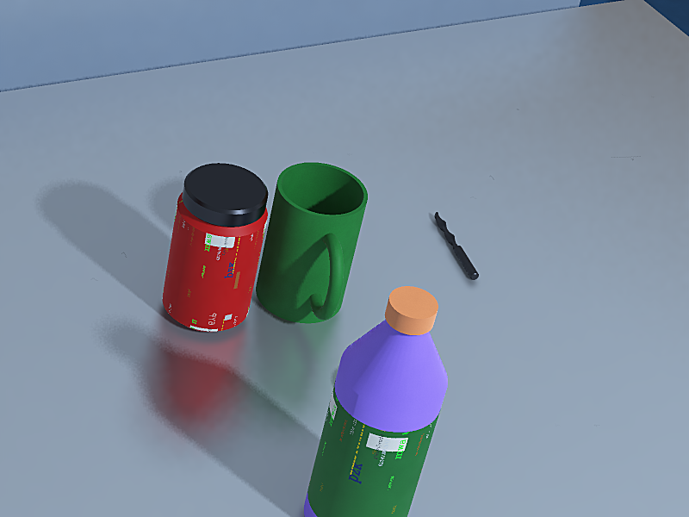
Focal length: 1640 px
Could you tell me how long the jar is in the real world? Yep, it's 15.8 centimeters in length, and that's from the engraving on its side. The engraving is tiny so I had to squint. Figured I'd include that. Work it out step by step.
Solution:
Actual size = 15.8 cm, as given
There's nothing to calculate: the length is 15.8 cm.
